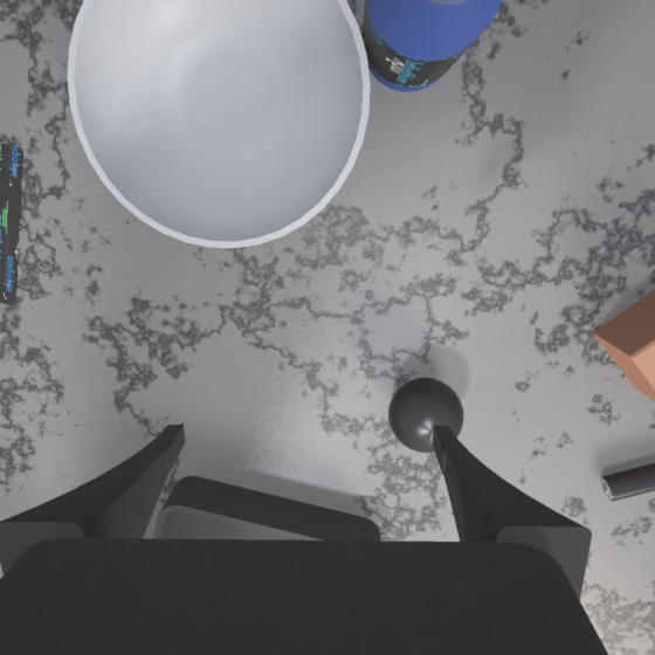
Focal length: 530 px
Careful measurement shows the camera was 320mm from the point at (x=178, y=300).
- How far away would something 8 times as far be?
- 2560mm.
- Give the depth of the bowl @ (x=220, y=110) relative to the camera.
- ~285mm.
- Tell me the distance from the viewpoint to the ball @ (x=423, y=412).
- ~289mm.
